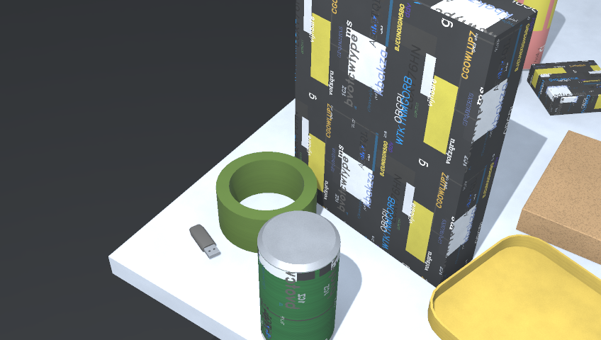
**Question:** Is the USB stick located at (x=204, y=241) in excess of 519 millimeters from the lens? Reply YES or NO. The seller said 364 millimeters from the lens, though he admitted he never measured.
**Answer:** YES

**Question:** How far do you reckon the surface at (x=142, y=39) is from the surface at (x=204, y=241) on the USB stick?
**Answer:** About 1698 millimeters.

